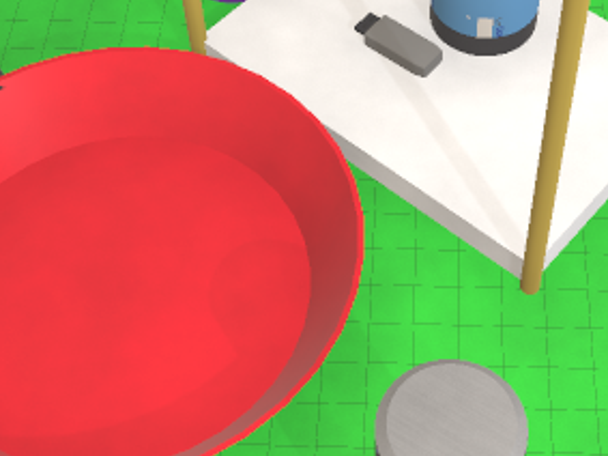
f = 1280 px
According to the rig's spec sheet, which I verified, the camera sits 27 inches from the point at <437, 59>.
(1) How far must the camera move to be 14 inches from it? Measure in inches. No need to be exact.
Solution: 13 inches
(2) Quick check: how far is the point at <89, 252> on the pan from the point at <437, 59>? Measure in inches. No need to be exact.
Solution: 8 inches
